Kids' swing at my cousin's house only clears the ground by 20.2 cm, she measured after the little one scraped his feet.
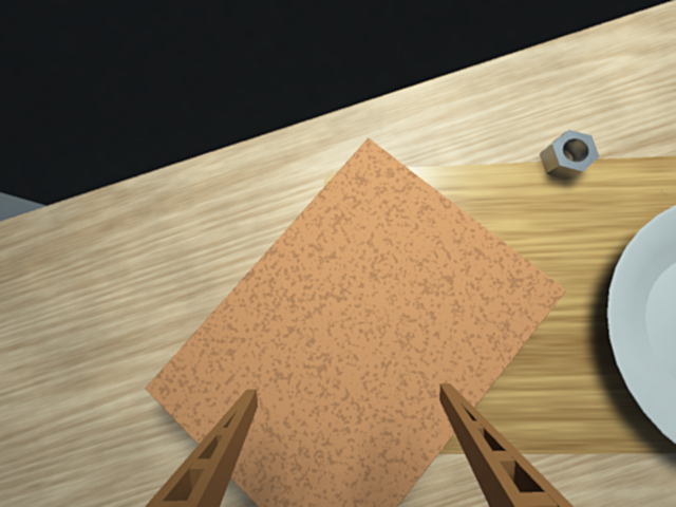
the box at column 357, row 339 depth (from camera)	19.4 cm
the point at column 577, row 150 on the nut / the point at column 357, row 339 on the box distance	24.2 cm
